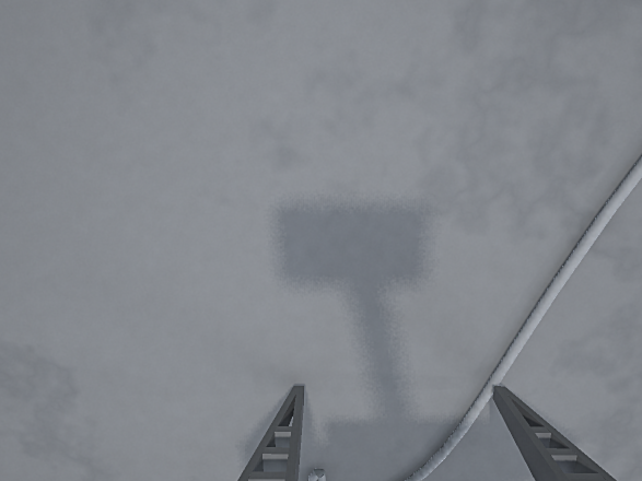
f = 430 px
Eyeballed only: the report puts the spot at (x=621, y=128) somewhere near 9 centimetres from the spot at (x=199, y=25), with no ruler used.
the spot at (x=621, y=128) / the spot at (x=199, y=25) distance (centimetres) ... 15
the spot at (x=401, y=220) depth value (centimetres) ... 16
